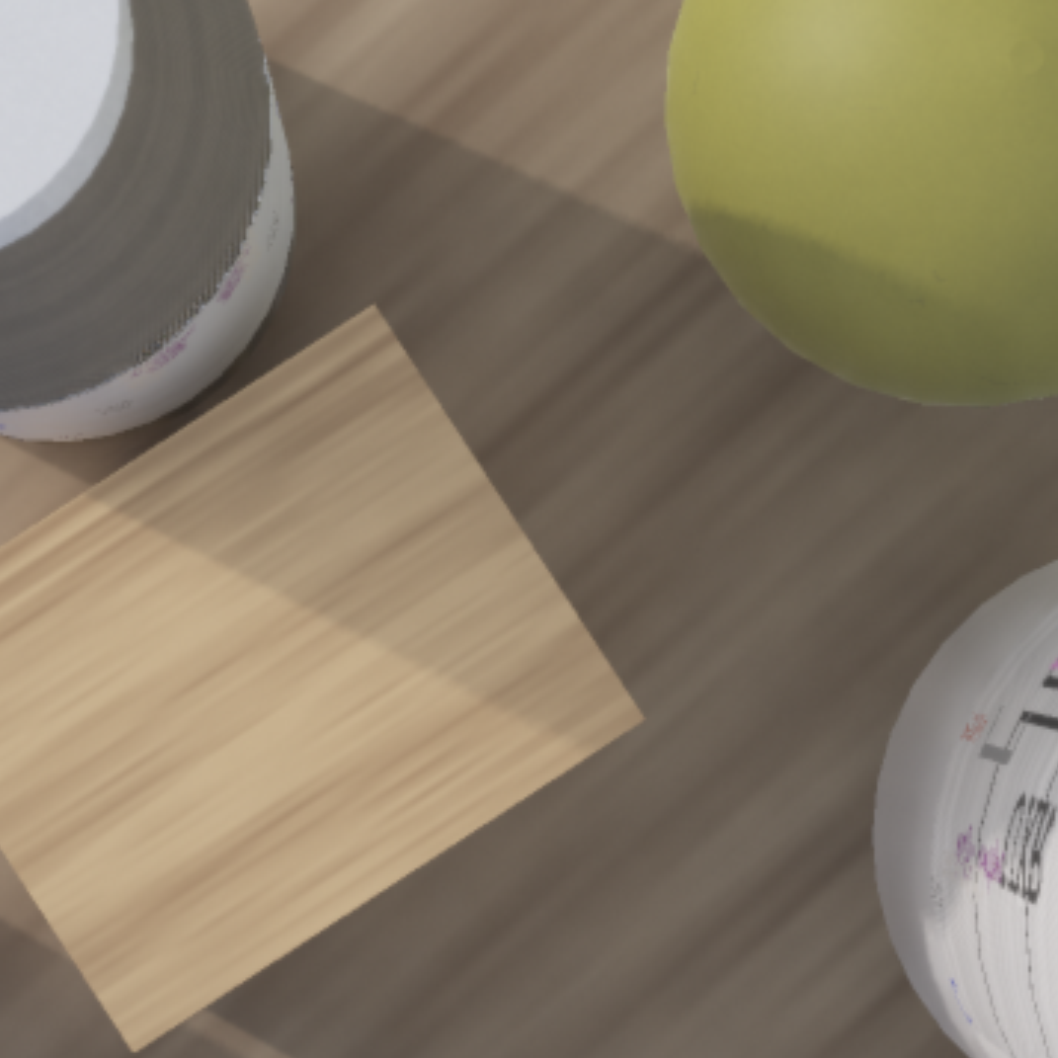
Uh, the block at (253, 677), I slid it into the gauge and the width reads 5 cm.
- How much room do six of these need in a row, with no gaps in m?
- 0.3 meters
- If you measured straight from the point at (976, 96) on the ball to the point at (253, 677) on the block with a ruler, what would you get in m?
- 0.075 meters
